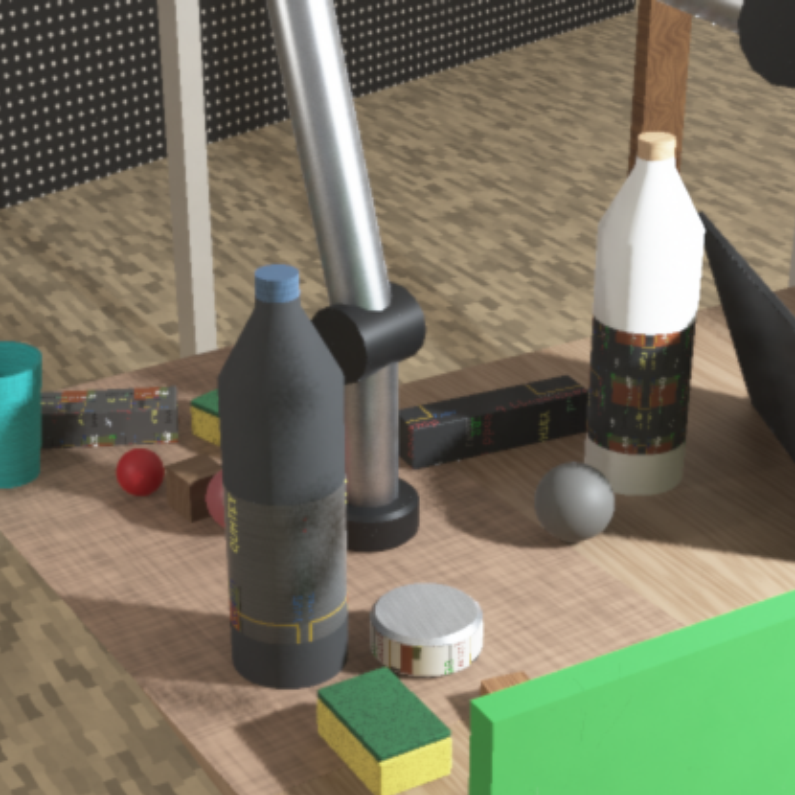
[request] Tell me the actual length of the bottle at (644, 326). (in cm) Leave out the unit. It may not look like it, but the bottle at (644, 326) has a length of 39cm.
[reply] 39
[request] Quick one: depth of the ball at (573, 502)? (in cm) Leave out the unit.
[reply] 176
